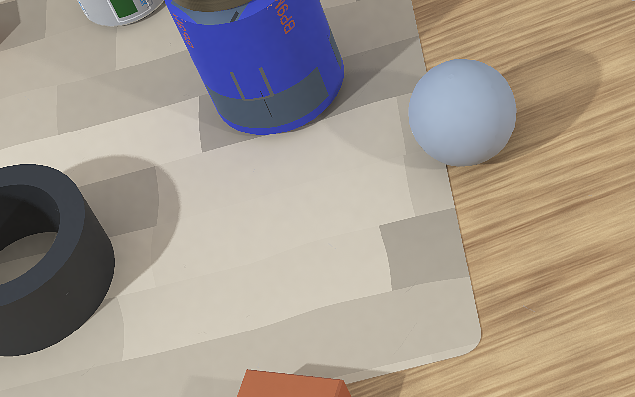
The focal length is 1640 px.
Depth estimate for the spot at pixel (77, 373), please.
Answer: 37.2 inches
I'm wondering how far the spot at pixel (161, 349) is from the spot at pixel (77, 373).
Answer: 2 inches
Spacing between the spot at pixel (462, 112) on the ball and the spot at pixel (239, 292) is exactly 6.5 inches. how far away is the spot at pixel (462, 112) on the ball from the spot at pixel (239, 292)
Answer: 6.5 inches
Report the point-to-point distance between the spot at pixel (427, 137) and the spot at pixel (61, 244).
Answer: 8.6 inches
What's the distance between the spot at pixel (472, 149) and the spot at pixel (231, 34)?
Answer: 6 inches
